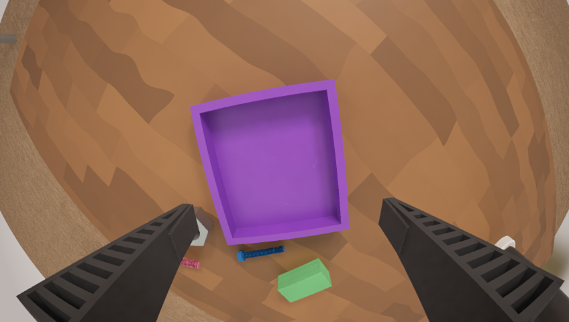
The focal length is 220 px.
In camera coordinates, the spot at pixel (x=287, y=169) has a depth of 8 inches.
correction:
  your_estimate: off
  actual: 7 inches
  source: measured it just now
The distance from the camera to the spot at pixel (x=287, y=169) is 7 inches.
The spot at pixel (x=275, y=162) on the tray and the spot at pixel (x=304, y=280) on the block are 5 inches apart.
